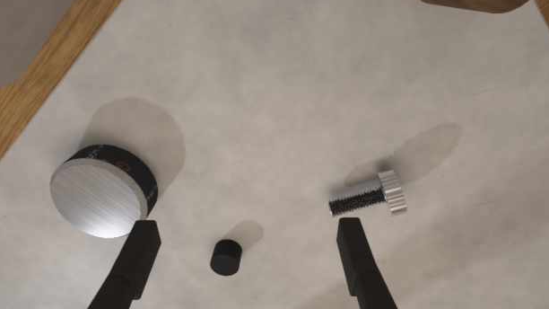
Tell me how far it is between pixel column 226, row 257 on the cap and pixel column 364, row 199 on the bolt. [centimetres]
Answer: About 14.6 centimetres, straight-line.
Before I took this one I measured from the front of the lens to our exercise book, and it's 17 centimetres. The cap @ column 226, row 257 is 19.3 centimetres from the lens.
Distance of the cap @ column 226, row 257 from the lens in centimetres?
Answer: 19.3 centimetres, going by the figure you gave.
